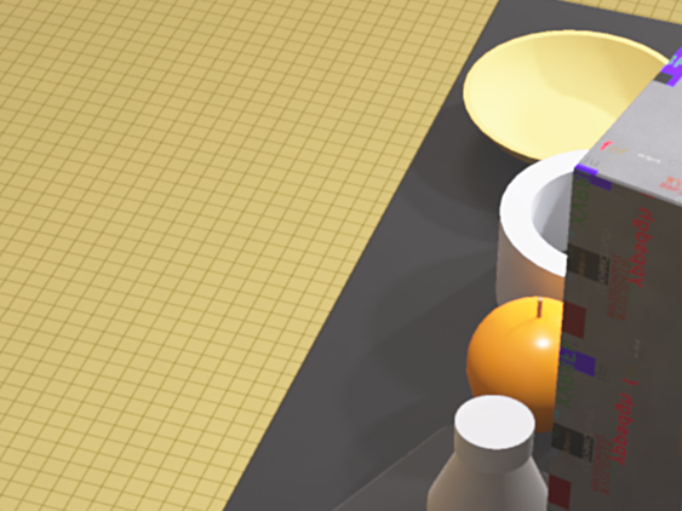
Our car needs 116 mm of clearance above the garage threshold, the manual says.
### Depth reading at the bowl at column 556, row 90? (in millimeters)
around 1511 mm

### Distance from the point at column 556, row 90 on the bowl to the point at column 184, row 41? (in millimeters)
around 1430 mm

